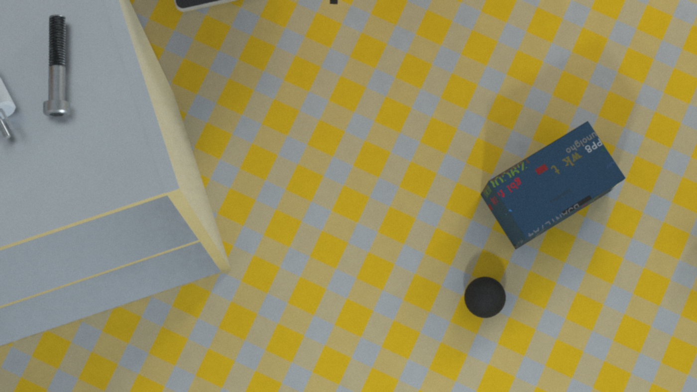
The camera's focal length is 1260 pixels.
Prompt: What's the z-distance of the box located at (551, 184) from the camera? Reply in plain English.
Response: Looks like 1.269 m.

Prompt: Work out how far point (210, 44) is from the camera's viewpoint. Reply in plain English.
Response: Estimated at 1.371 m.

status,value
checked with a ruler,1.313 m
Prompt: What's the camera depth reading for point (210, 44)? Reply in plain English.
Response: The depth is 1.313 m.

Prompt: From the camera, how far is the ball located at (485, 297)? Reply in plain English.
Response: It's 1.226 m away.

